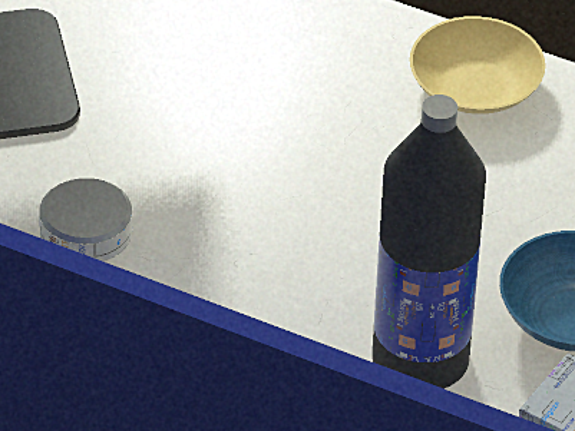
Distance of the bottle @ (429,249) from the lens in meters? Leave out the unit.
3.08
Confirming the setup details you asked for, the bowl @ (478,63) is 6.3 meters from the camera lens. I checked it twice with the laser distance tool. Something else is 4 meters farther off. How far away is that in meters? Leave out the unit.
10.3
